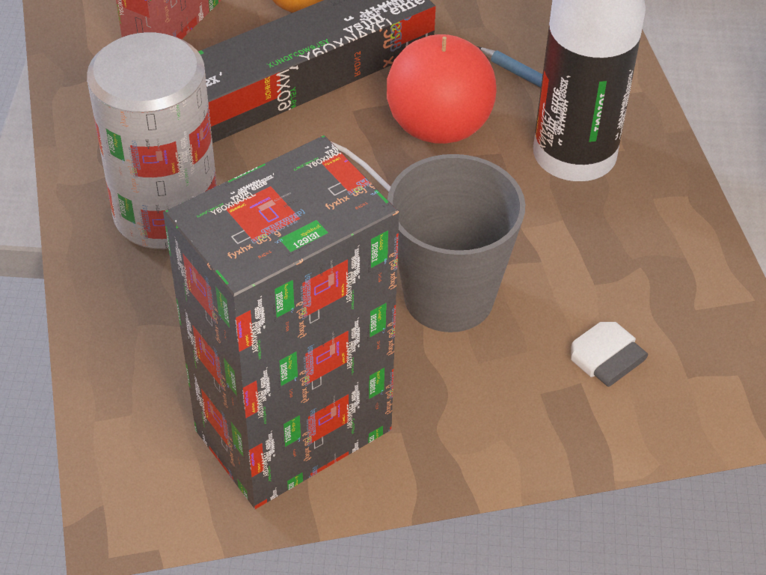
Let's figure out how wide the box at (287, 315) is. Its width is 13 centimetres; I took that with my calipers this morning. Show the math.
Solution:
Physical size ≈ 13.0 cm, as given
No estimate is needed, so the answer is 13.0 cm.
